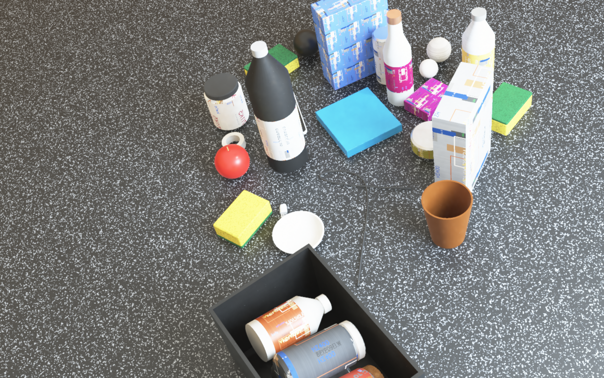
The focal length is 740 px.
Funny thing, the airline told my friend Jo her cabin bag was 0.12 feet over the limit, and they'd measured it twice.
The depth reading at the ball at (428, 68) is 5.5 feet.
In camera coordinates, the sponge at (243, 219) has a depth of 4.8 feet.
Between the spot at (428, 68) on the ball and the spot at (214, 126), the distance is 1.7 feet.
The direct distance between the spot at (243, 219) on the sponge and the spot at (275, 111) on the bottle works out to 0.7 feet.
